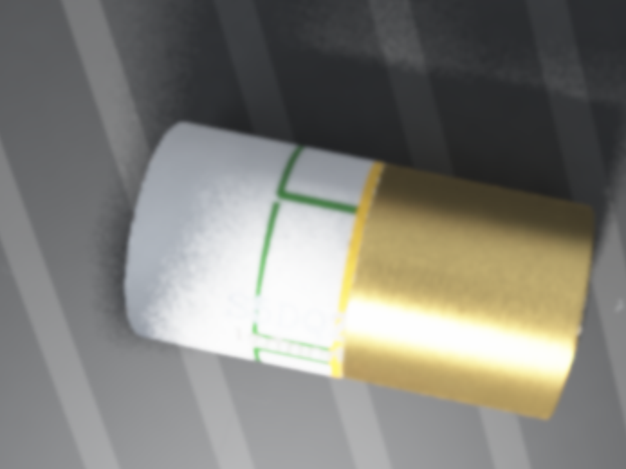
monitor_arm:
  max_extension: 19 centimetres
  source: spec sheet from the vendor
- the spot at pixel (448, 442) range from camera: 14.7 centimetres
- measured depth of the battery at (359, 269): 11.7 centimetres
